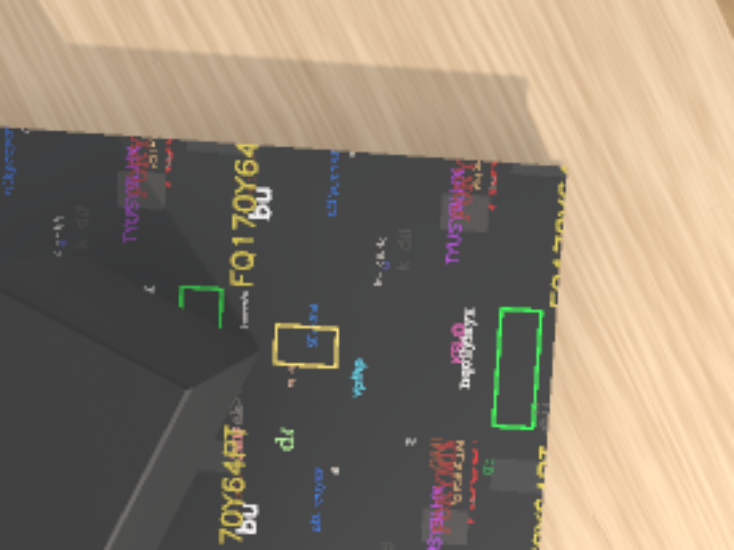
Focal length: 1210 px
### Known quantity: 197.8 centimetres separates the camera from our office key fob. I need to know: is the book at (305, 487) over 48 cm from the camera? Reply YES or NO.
NO.

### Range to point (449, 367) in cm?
29.9

